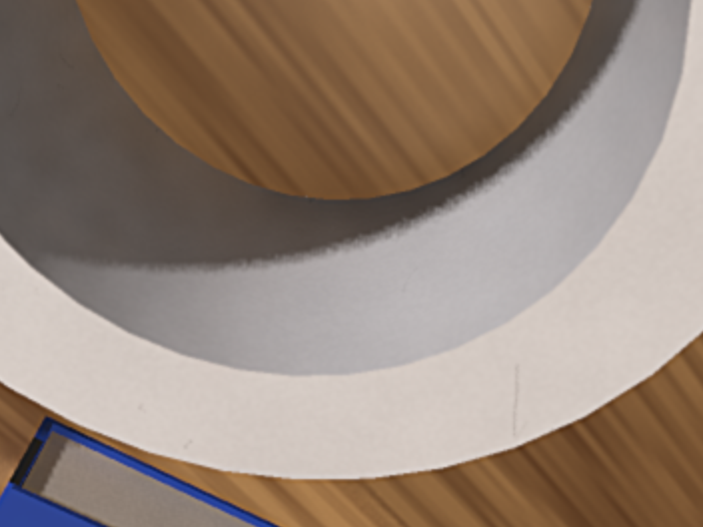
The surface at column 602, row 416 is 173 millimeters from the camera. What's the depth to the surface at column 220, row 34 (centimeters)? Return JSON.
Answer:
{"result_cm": 14.2}
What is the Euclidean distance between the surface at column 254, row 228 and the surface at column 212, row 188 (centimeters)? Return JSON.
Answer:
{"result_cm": 1.1}
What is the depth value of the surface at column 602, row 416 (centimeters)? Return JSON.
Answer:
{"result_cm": 17.3}
